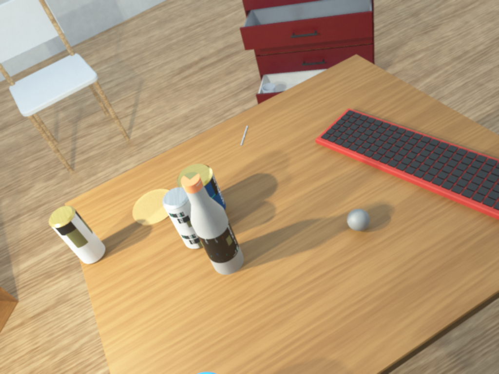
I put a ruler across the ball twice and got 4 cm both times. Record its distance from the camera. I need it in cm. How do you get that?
Actual size ~ 4.0 cm, as given
Endpoints: (347, 220), (369, 220)
Apparent size = 369 - 347 = 22 px
Focal length ~ 420 px
Depth = focal length * actual size / apparent size = 420 * 4.0 / 22 = 76.4 cm
